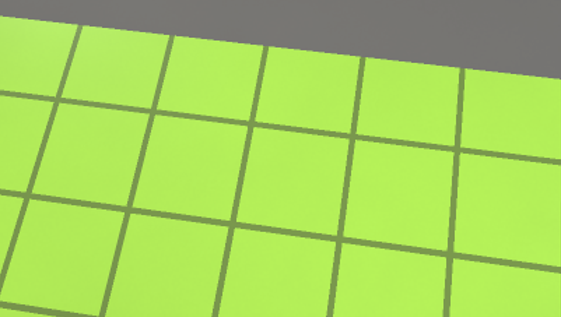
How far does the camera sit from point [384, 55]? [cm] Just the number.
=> 15.7
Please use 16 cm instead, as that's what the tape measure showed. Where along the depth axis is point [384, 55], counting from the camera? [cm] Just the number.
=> 16
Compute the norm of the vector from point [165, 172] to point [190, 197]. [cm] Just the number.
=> 0.9
